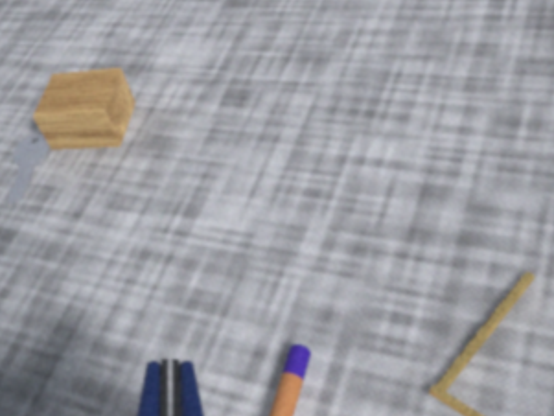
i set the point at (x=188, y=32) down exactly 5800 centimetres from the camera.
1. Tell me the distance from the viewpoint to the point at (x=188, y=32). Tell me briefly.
About 39.7 centimetres, going by the photo. Is 5800 centimetres a typo?
